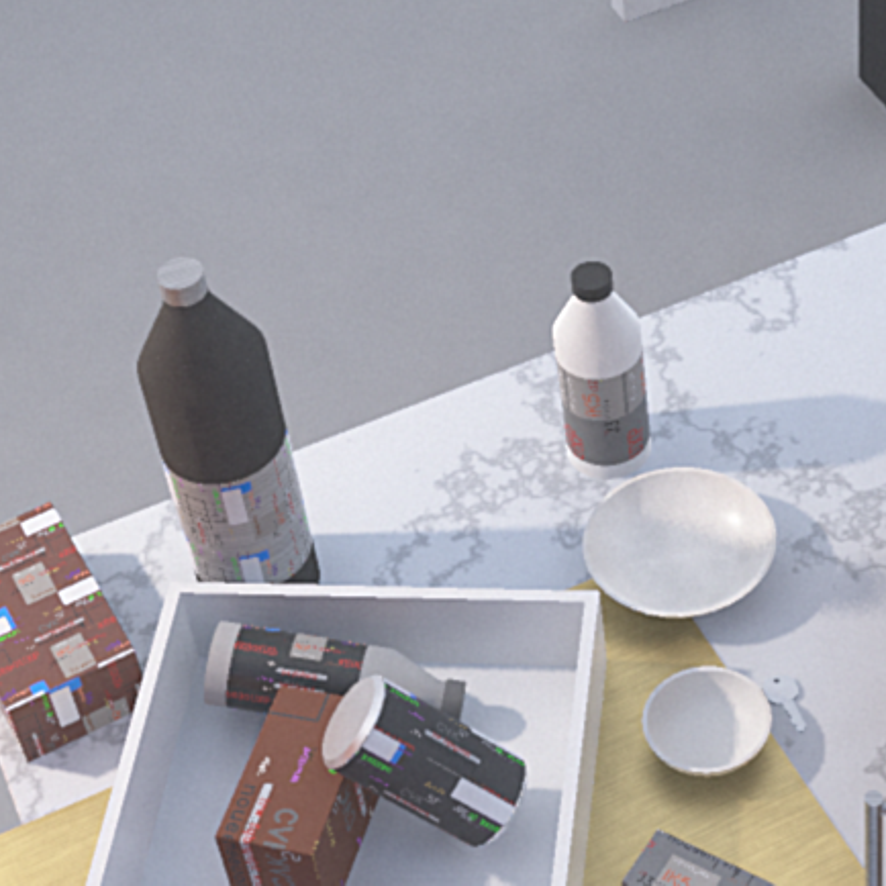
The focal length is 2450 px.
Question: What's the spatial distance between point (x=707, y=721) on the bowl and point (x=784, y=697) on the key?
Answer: 0.2 ft

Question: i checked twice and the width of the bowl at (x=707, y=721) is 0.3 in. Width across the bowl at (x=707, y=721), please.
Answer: Roughly 0.3 ft. The 0.3 in figure must have the wrong number or unit.

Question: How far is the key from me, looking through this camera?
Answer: 5.5 ft

